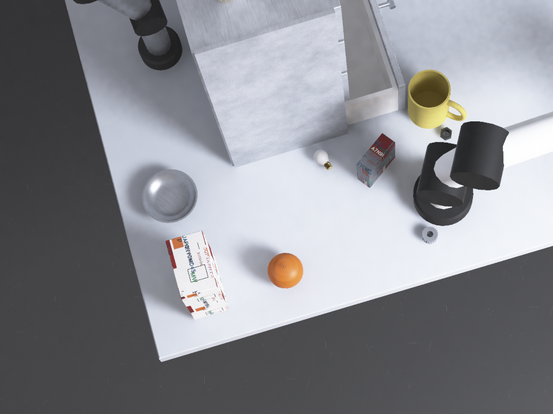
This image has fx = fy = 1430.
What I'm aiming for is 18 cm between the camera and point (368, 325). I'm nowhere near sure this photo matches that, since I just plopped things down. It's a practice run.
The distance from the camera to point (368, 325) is 326 cm.
